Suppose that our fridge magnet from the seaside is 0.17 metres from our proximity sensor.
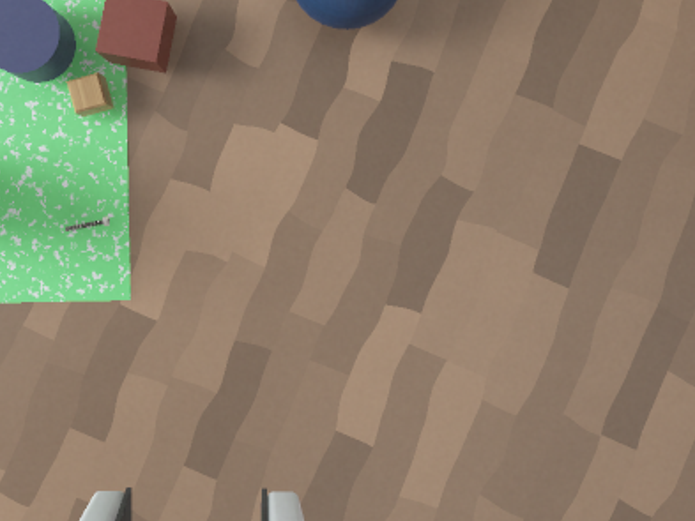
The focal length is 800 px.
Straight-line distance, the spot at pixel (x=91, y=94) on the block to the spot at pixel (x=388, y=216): 0.18 metres.
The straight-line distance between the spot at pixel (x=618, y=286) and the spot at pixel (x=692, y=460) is 0.11 metres.
